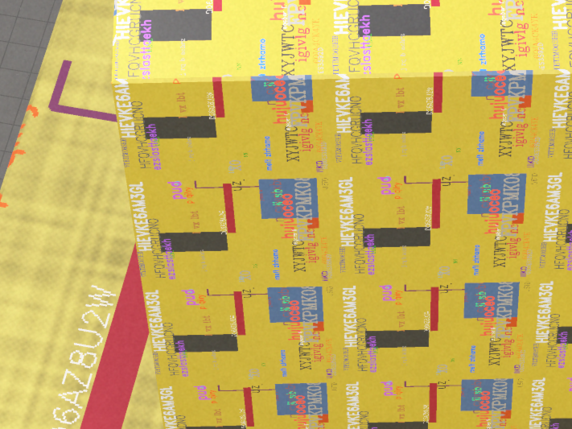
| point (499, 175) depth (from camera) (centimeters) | 73.1 |
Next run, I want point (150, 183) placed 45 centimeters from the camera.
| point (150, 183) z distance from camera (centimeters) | 73.3 |
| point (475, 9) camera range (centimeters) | 70.3 |
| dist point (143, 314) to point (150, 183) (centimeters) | 25.5 |
